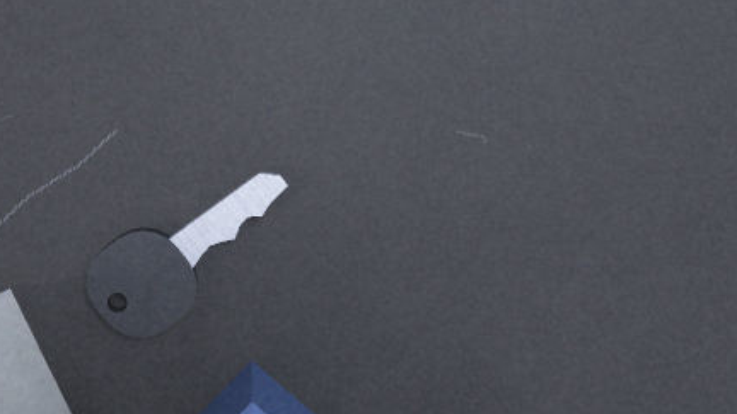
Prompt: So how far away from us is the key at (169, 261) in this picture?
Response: around 20.2 centimetres

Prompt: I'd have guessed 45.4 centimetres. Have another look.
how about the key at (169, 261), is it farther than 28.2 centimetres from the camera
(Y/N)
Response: N

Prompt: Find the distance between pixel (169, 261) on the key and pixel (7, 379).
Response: around 3.8 centimetres

